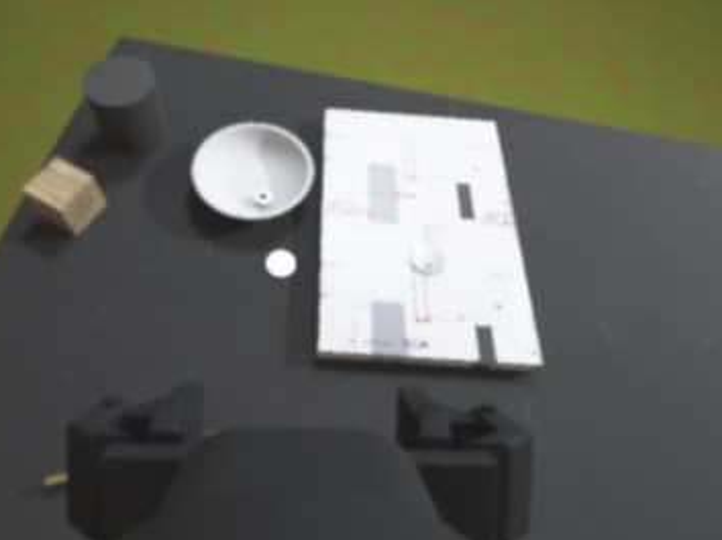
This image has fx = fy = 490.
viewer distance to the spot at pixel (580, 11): 78 inches.
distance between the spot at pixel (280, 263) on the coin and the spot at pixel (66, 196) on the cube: 7 inches.
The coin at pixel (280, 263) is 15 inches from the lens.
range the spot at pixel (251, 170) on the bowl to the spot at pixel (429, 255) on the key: 7 inches.
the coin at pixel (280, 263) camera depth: 15 inches.
